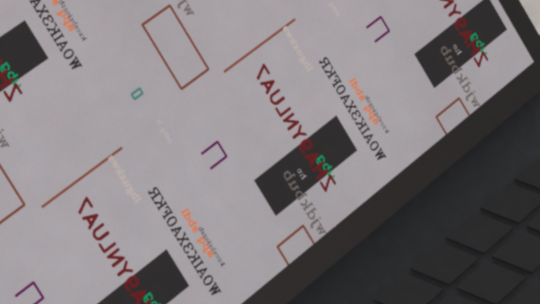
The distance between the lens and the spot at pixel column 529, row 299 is 30.6 in.
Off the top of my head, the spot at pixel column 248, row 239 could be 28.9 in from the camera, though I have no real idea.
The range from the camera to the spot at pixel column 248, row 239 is 31 in.
